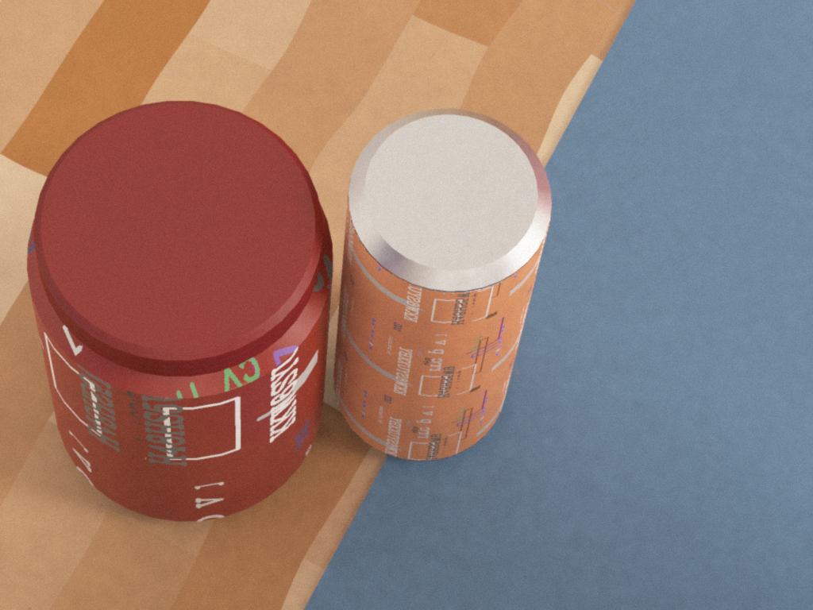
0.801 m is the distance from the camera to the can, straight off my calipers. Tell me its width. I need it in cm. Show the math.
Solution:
Distance = 80.1 cm, as given
Edge pixels: (341, 273), (530, 296)
Apparent size = sqrt((530 - 341)^2 + (296 - 273)^2) = 190 px
Focal length ≈ 2460 px
Real size = distance * apparent size / focal length = 80.1 * 190 / 2460 = 6.2 cm
